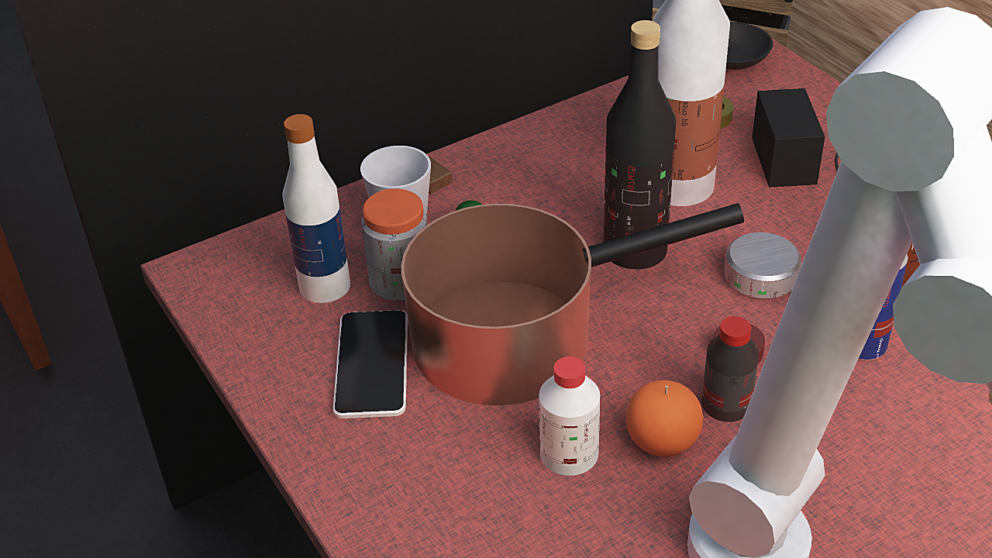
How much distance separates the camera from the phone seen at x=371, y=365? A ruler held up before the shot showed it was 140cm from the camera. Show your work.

Distance ≈ 140.0 cm (your figure)
Answer: 140.0 cm
